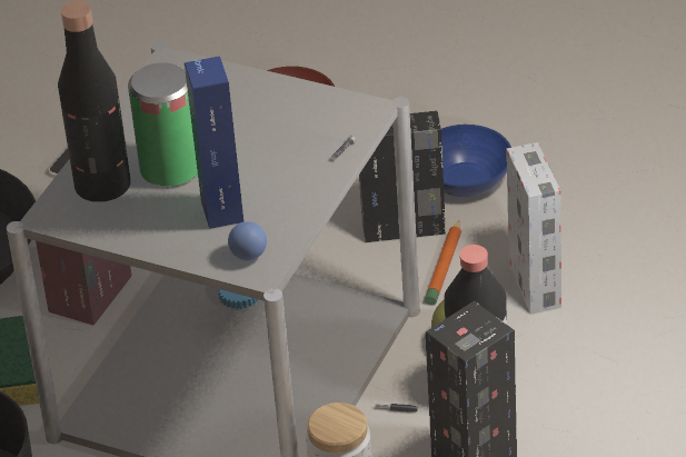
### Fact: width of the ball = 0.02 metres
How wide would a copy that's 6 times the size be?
0.12 metres

